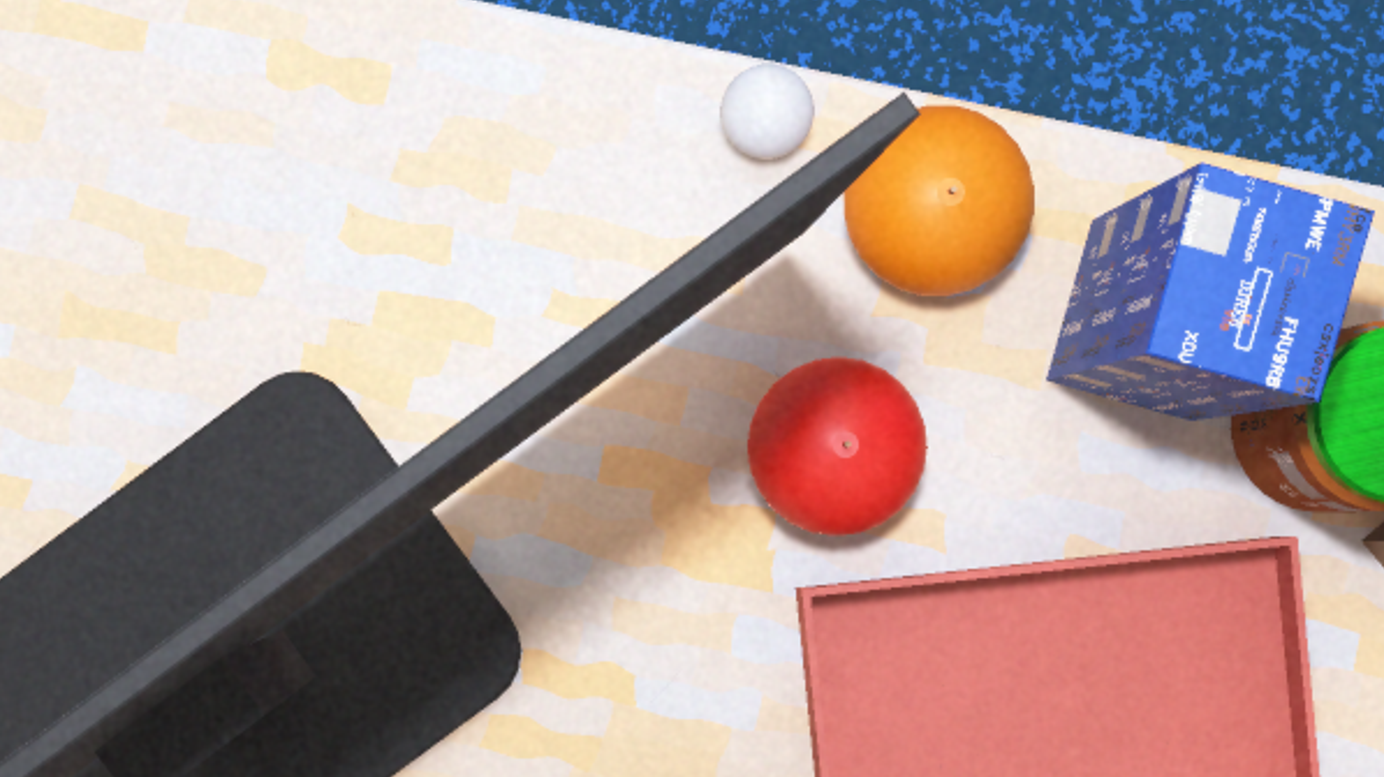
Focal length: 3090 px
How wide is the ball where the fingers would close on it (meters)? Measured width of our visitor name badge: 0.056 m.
0.04
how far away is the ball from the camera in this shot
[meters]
1.29
